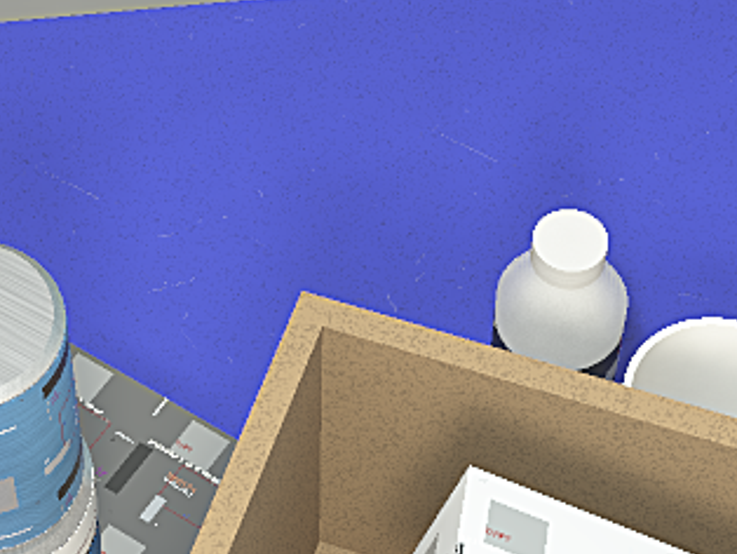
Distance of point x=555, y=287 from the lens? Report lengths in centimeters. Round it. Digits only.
109

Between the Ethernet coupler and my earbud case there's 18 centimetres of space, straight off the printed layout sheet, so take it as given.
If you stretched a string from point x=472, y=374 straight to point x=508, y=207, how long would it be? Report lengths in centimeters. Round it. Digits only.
26

